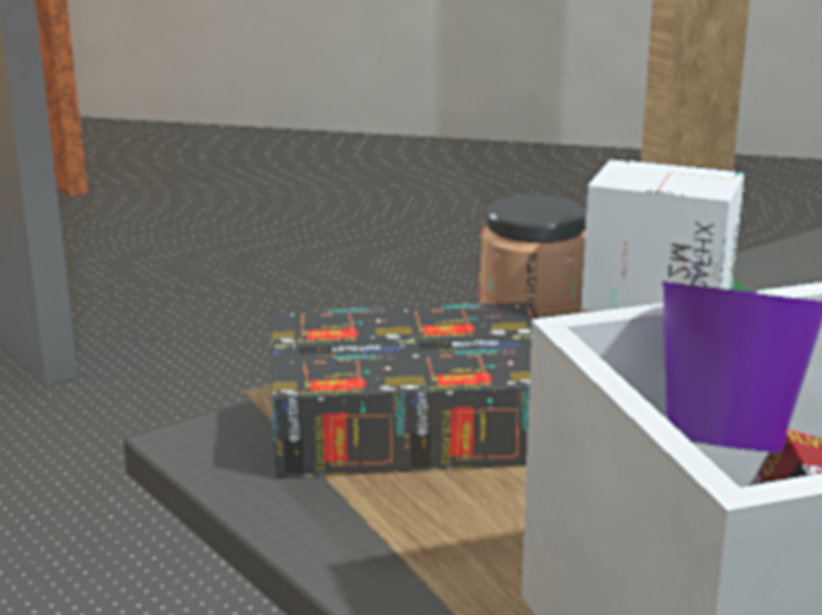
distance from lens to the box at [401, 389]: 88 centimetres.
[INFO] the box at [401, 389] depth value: 88 centimetres.
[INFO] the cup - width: 6.6 centimetres.
